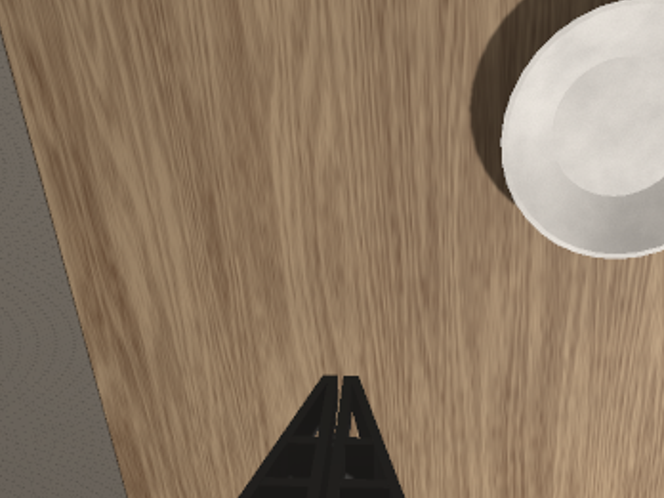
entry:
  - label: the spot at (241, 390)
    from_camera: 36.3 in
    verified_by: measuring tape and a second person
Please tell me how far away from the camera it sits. The depth is 36.3 in.
